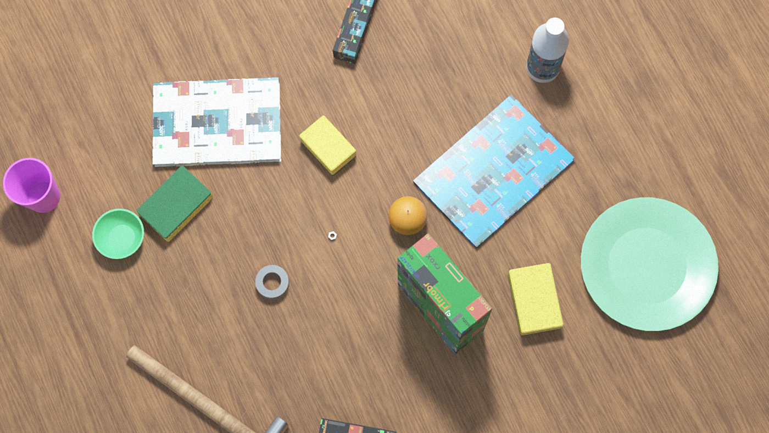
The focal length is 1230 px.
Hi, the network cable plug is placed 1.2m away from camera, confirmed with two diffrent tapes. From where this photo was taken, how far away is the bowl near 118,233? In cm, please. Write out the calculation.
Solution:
True span ≈ 8.8 cm
Opposite edges: (92, 233), (143, 233)
Span in the image = 143 − 92 = 51 px
Distance from the camera = focal length × true span ÷ span in the image = 1230 × 8.8 ÷ 51 = 212.2 cm
